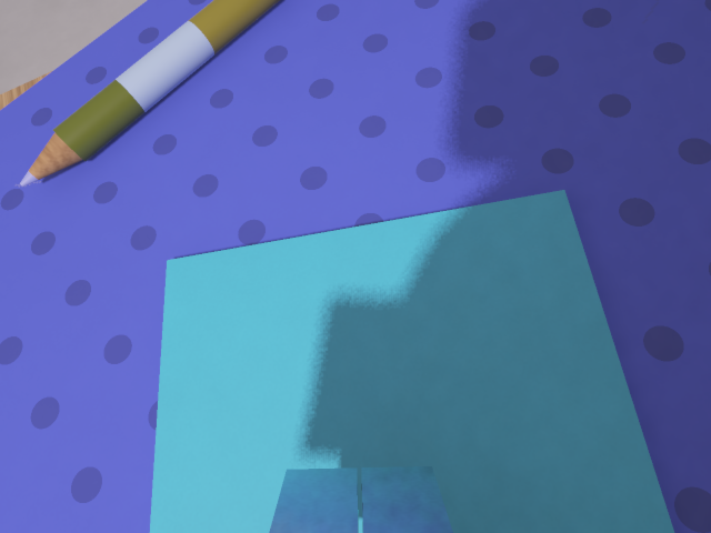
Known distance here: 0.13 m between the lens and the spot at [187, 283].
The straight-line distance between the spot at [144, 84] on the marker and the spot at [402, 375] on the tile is 0.11 m.
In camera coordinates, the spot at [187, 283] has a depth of 0.13 m.
